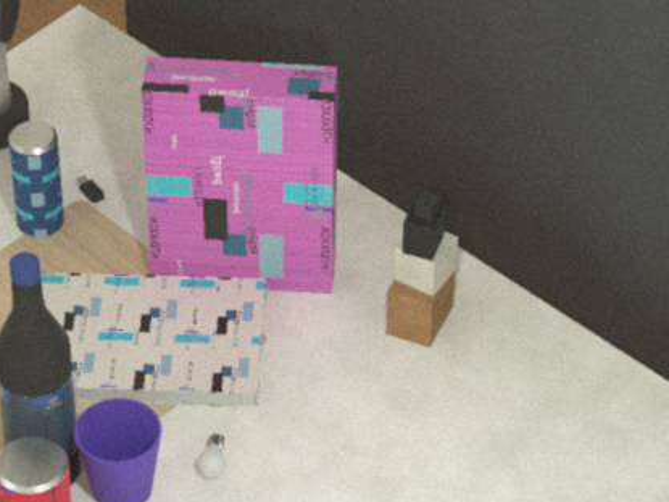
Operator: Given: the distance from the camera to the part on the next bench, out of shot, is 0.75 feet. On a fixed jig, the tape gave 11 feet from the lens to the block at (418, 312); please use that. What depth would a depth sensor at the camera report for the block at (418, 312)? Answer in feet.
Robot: It's 11 feet away.
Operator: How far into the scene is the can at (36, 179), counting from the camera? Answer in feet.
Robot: 11.3 feet from the camera.
